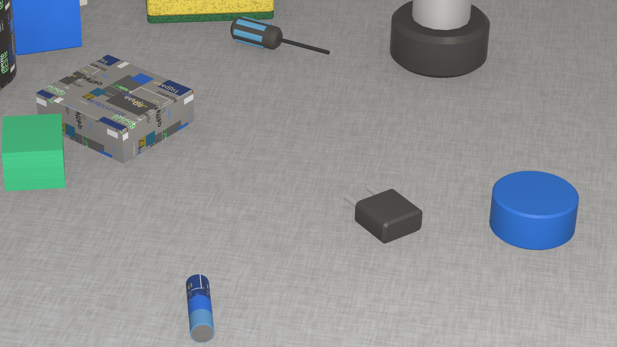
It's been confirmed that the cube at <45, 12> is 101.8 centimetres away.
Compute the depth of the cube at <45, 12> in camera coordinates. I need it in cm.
101.8 centimetres.
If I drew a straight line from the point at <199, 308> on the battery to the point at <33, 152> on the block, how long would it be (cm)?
15.5 centimetres.
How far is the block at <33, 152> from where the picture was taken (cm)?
88.7 centimetres.
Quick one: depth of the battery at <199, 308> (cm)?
79.3 centimetres.
